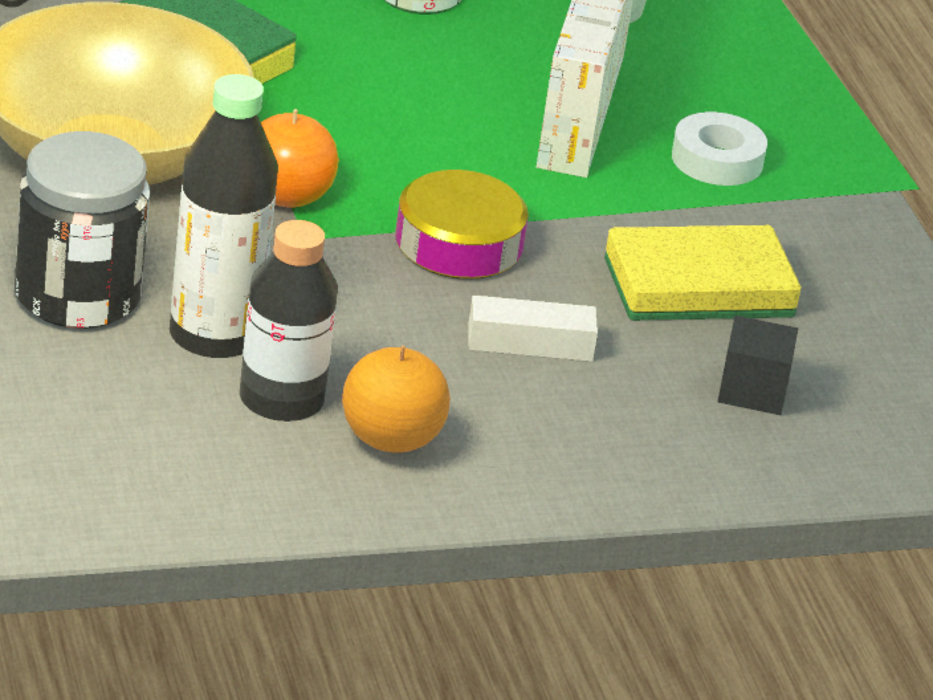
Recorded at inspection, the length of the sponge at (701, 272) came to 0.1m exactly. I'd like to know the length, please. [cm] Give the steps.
Physical span ≈ 10.0 cm (as stated)
No estimate is needed, so the answer is 10.0 cm.
